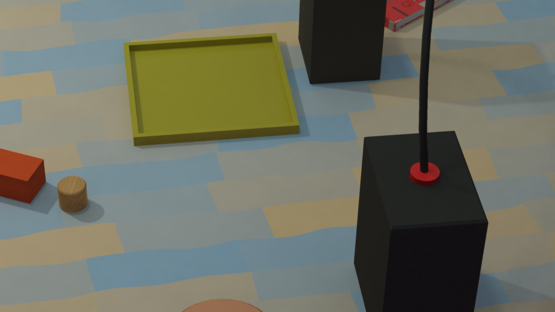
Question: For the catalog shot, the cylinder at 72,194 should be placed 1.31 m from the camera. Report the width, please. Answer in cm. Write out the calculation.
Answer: Depth ≈ 121.3 cm
Edge pixels: (58, 195), (86, 193)
Size in the image = √((86 - 58)² + (195 - 193)²) = 28 px
Focal length ≈ 1420 px
Physical size = depth · size in the image / focal length = 121.3 · 28 / 1420 = 2.4 cm
